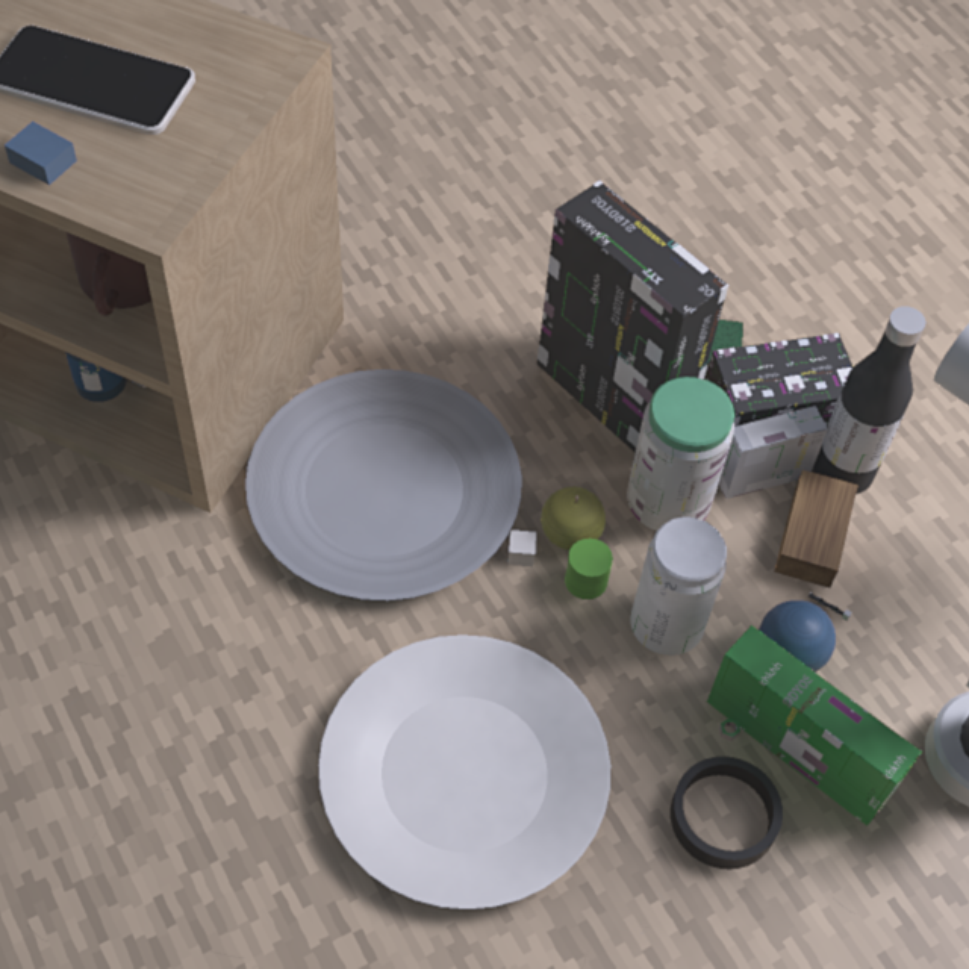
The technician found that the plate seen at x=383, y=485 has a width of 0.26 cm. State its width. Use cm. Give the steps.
0.26 cm can't be right, so I'll go by the picture.
Distance from the camera ≈ 148.8 cm
Opposite edges: (246, 484), (520, 484)
Apparent size = 520 - 246 = 274 px
Focal length ≈ 1570 px
Physical size = distance from the camera × apparent size / focal length = 148.8 × 274 / 1570 = 26.0 cm
